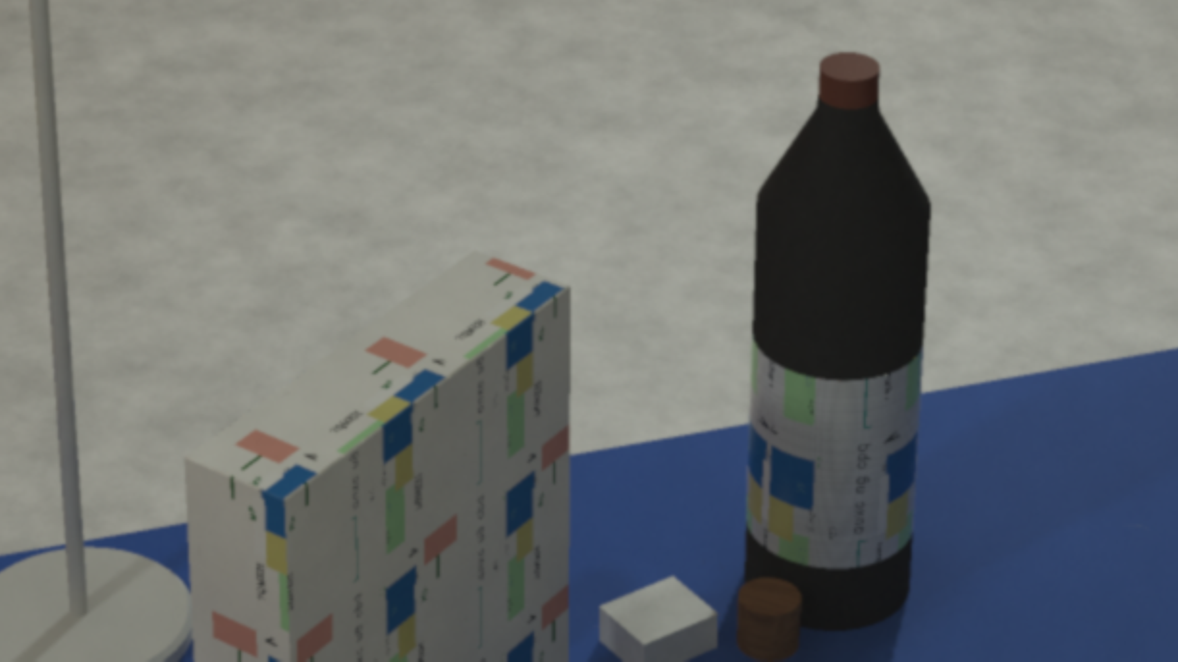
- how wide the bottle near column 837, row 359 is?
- 9 cm
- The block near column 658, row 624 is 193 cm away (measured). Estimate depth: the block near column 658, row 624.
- 193 cm
